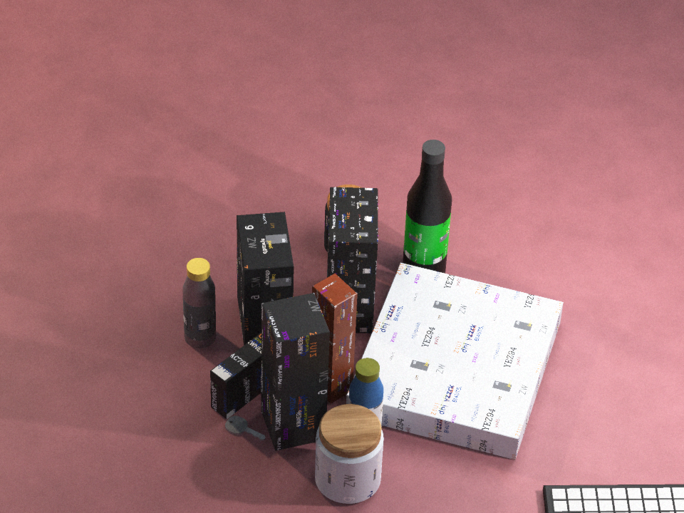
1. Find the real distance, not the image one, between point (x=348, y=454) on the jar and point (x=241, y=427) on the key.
0.2 metres
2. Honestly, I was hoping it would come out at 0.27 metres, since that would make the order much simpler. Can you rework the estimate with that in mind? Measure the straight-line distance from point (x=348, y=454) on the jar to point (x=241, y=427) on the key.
0.2 metres
